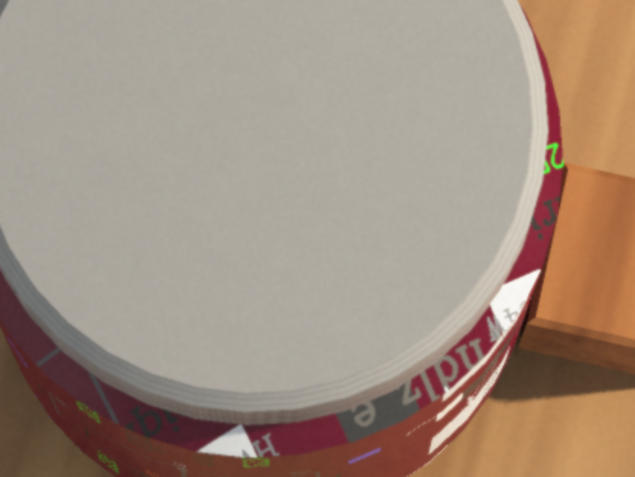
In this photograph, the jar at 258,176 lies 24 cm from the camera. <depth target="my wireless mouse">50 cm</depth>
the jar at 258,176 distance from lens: 24 cm
